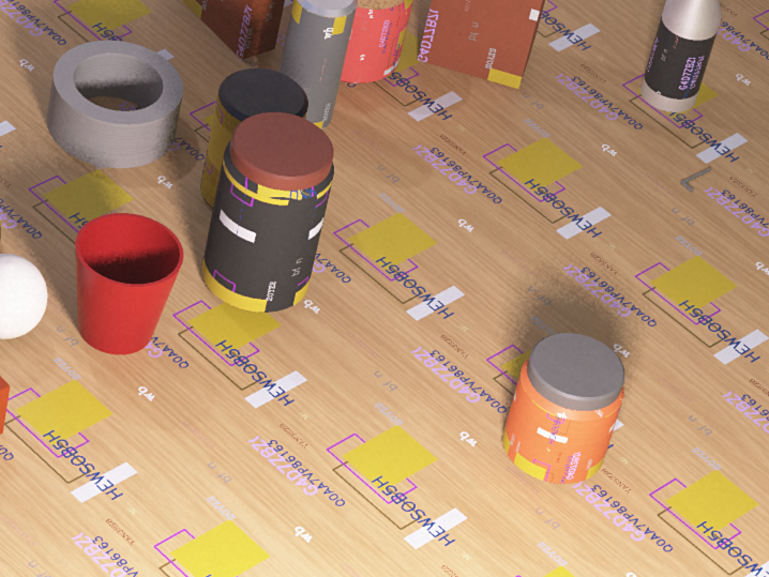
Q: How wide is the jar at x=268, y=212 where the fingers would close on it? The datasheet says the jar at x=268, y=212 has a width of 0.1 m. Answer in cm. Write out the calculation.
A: True size: about 10.0 cm (as stated)
So the width is 10.0 cm.
